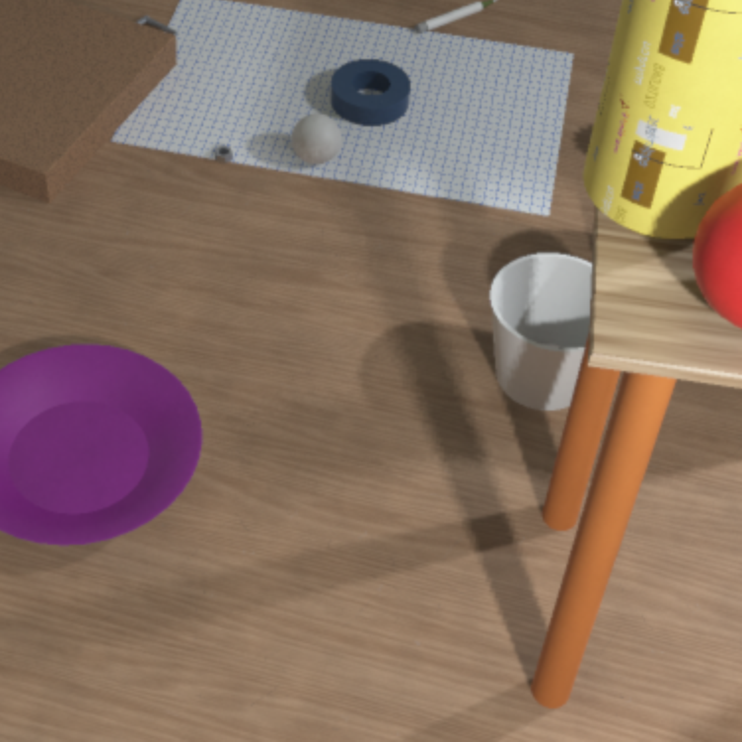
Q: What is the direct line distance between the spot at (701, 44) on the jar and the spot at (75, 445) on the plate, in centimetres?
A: 51.6
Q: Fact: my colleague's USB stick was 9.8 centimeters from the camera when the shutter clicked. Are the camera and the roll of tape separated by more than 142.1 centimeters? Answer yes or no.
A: No.
